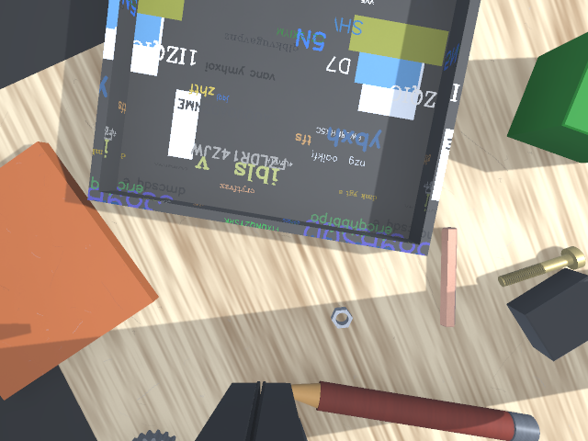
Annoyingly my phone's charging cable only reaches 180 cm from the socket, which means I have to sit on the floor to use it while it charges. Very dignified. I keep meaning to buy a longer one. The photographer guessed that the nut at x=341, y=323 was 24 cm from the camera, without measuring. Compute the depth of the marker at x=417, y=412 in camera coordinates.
Approx. 19.5 cm

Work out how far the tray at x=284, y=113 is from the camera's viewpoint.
Approx. 18.9 cm

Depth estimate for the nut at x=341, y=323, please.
Approx. 20.1 cm

